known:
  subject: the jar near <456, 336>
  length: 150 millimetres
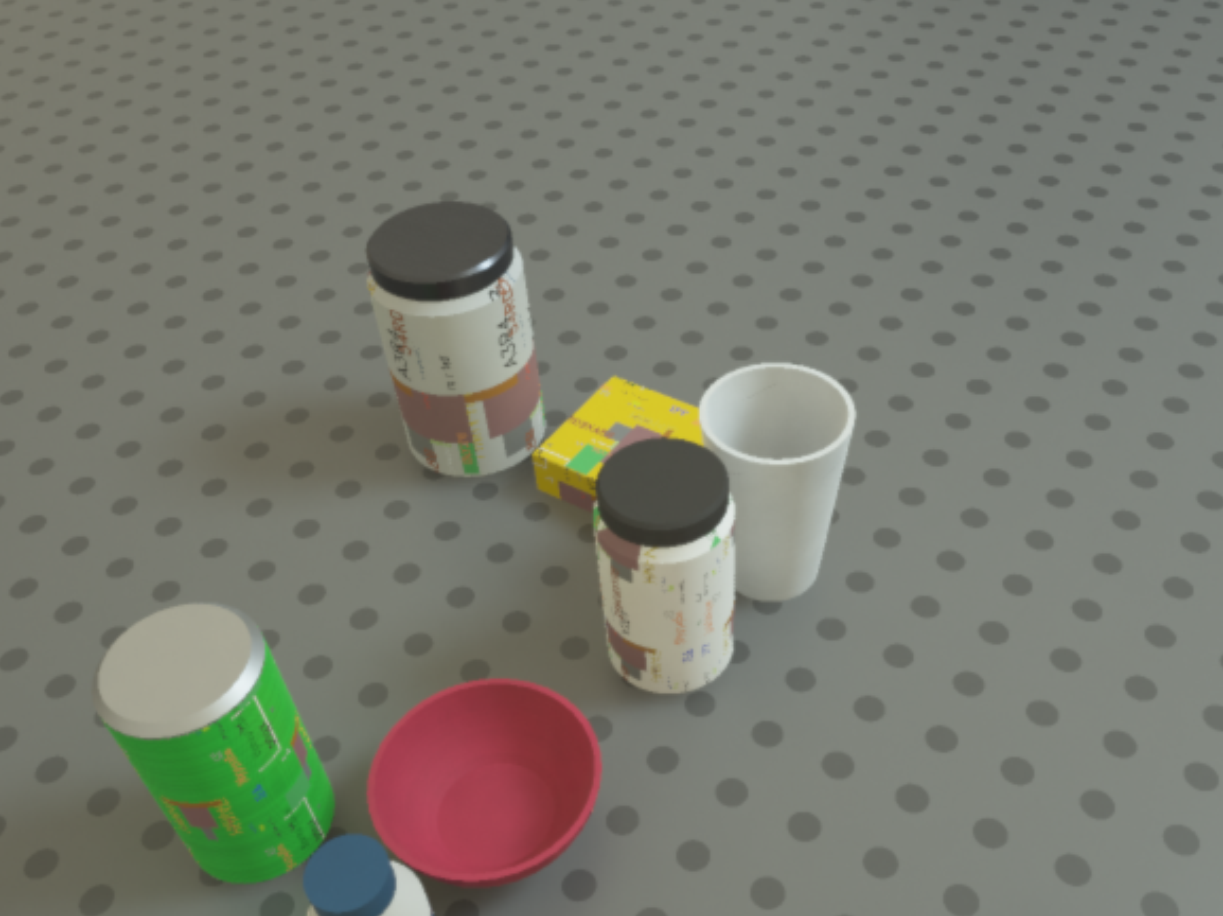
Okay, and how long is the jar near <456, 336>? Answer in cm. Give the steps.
Actual size = 15.0 cm, as given
No estimate is needed, so the answer is 15.0 cm.
